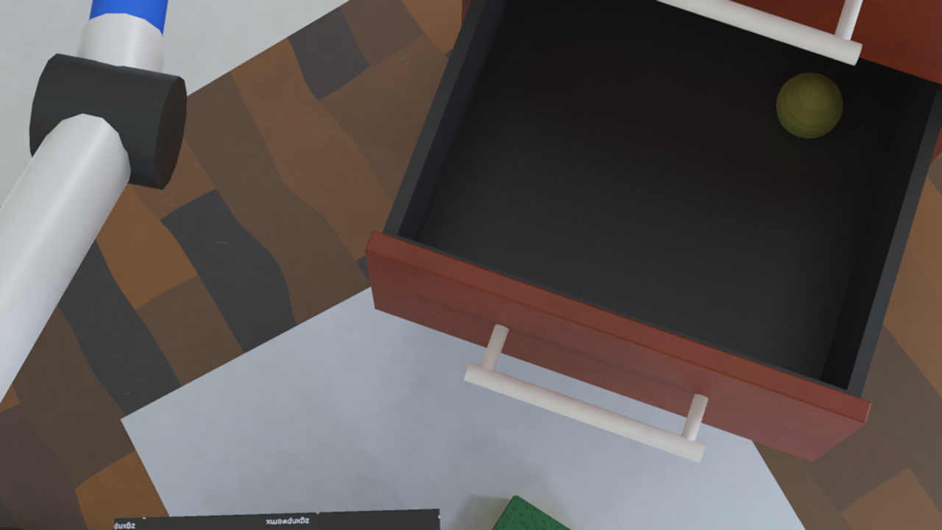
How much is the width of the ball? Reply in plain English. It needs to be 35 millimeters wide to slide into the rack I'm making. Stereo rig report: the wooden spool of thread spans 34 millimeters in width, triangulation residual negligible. The physical width of the ball comes out to 39 millimeters.
